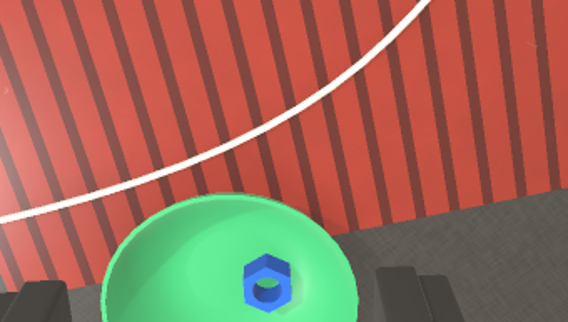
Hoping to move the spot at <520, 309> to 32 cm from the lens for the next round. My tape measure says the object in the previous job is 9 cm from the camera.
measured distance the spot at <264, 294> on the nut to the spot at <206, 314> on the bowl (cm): 5
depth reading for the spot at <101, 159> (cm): 44
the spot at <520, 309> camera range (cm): 50
